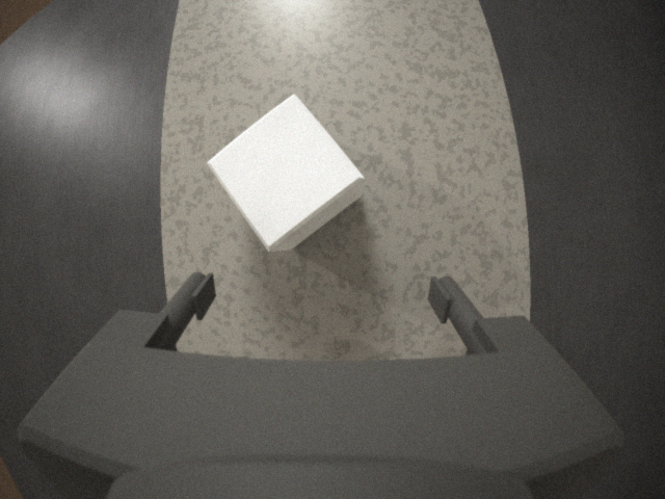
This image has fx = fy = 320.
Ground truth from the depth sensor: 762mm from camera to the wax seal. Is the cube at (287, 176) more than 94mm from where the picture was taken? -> yes
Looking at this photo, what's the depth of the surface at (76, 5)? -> about 173mm
